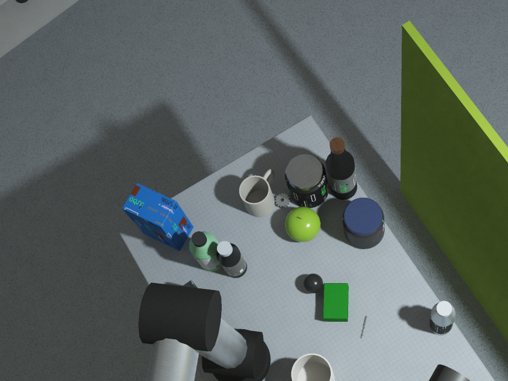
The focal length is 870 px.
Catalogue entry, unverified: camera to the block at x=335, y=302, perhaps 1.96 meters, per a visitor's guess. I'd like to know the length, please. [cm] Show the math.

Depth ≈ 182.6 cm
Edges: (335, 321), (336, 283)
Apparent size = sqrt((336 - 335)^2 + (321 - 283)^2) = 38 px
True size = depth * apparent size / focal length = 182.6 * 38 / 870 = 8.0 cm
